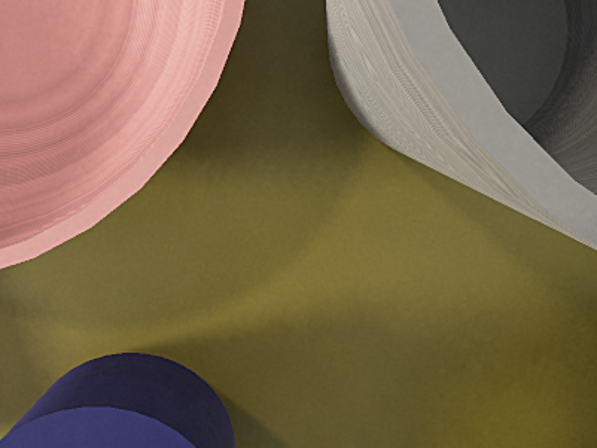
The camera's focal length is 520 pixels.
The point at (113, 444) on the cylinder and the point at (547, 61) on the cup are 132mm apart.
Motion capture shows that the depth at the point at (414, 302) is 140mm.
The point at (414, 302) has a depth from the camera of 140mm.
